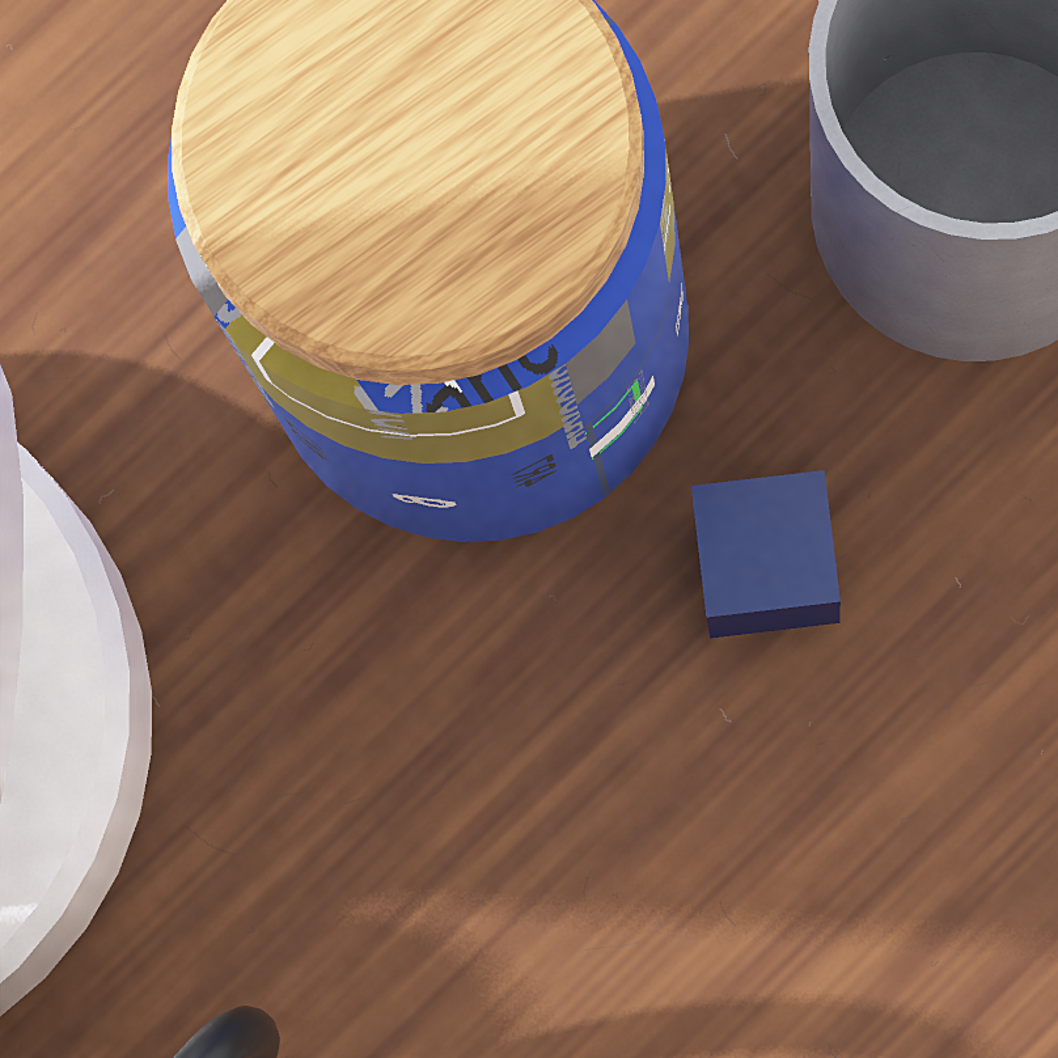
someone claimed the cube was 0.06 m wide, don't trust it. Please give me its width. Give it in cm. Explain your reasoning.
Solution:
Depth ≈ 80.8 cm
Opposite edges: (701, 562), (833, 546)
Size in the image = √((833 − 701)² + (562 − 546)²) = 133 px
Focal length ≈ 4200 px
True size = depth × size in the image ÷ focal length = 80.8 × 133 ÷ 4200 = 2.6 cm
